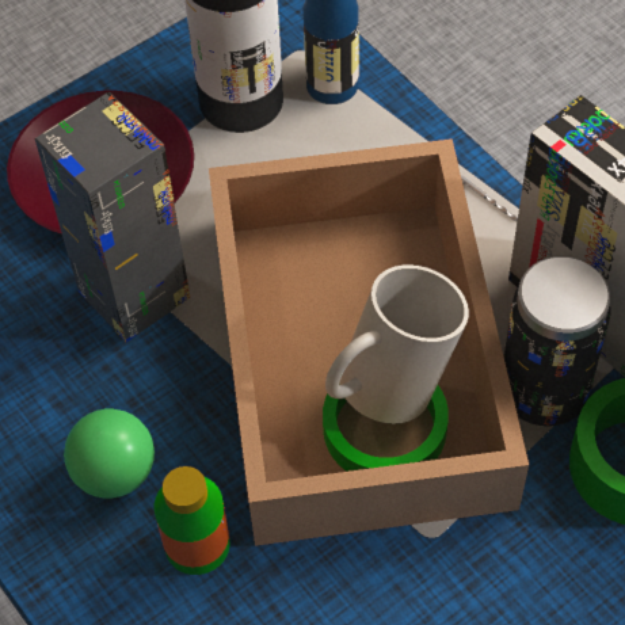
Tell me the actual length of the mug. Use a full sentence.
The longest visible dimension of the mug is 0.118 metres.
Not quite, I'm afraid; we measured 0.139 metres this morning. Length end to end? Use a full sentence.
The true length of the mug, not its pixel size, is 0.139 metres.
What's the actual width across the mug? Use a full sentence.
The mug measures 0.082 metres across.
